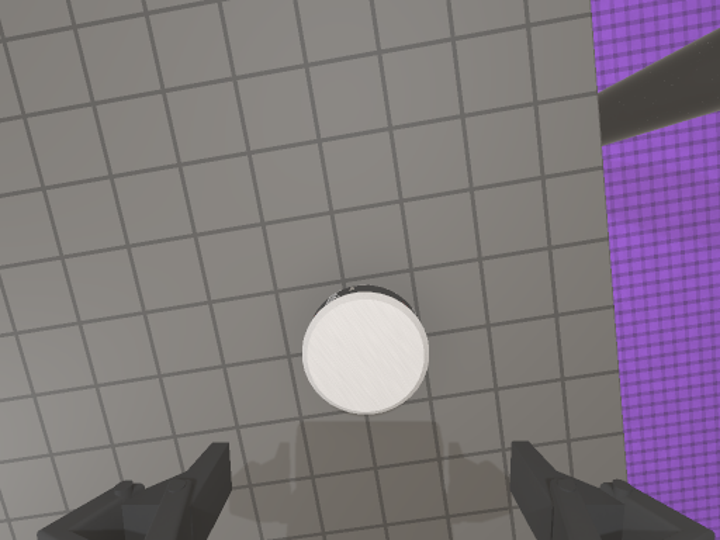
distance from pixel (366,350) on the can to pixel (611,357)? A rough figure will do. 0.19 m.
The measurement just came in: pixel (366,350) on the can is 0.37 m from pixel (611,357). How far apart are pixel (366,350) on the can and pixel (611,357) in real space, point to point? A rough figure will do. 0.37 m.
